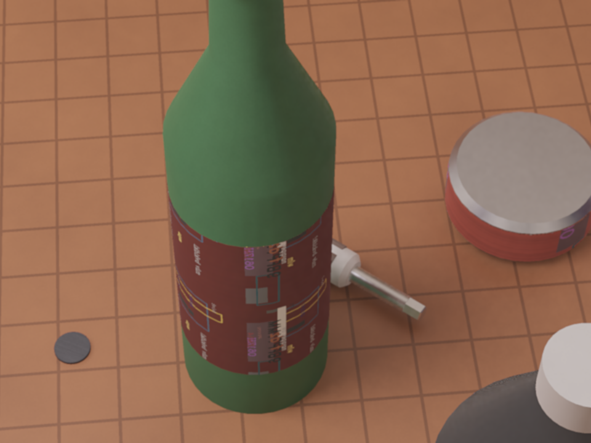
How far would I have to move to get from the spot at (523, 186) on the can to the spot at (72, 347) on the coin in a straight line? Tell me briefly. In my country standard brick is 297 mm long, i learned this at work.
They're about 257 mm apart.
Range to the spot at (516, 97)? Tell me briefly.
It's 966 mm away.
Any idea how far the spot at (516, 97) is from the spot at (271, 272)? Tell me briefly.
I'd say 288 mm.
